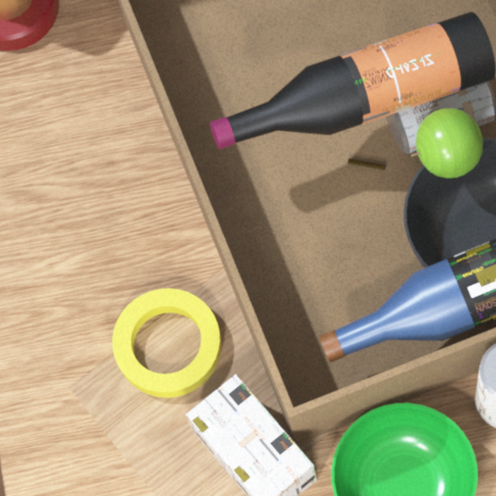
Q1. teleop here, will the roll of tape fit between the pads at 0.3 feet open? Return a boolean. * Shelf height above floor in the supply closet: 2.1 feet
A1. False

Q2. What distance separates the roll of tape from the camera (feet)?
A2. About 6.4 feet

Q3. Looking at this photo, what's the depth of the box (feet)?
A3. About 6 feet

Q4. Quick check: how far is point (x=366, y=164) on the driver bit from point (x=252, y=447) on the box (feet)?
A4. About 1.2 feet

